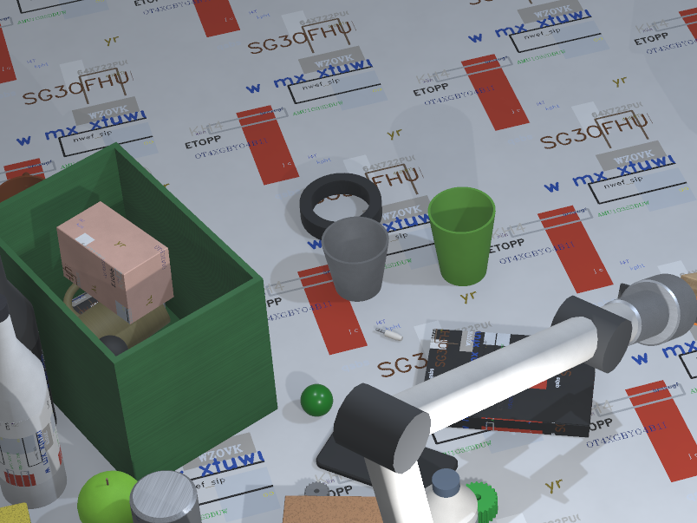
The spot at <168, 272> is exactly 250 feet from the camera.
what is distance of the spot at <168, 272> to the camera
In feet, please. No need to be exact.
Roughly 9 feet. The 250 feet figure must have the wrong number or unit.
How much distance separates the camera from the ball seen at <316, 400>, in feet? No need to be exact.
9 feet.
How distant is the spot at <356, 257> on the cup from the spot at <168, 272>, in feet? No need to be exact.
1 foot.
